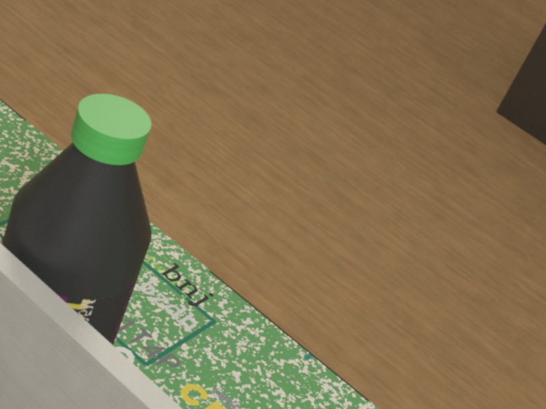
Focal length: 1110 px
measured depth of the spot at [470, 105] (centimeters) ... 293
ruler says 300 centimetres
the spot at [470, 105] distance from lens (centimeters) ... 300
